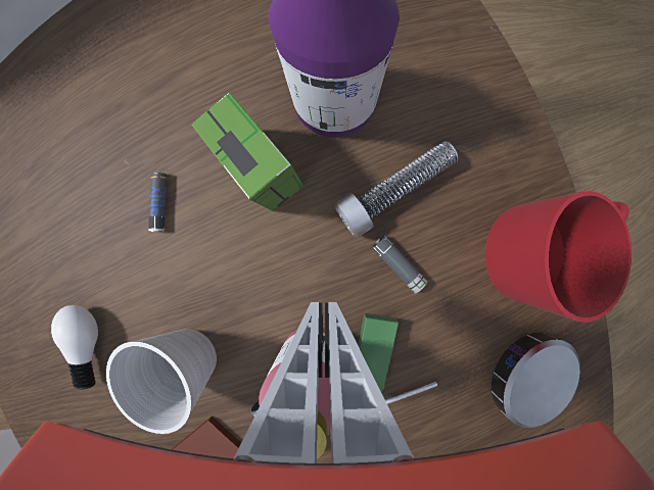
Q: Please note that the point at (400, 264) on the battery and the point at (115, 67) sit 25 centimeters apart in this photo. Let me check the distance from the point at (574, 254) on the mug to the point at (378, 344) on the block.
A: about 13.9 centimeters
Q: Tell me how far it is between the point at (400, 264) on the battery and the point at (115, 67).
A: 25 centimeters
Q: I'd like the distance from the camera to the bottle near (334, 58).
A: about 10.4 centimeters
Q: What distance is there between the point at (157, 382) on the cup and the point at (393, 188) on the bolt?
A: about 17.8 centimeters
